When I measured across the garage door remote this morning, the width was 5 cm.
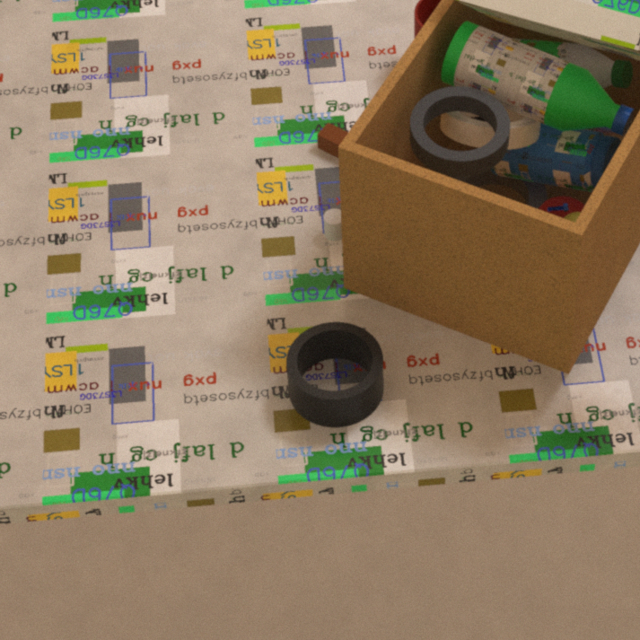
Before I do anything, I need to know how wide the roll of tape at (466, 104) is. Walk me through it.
Distance ~ 206.4 cm
Edges: (409, 131), (509, 131)
Apparent size = 509 - 409 = 100 px
Focal length ~ 2030 px
Actual size = distance * apparent size / focal length = 206.4 * 100 / 2030 = 10.2 cm
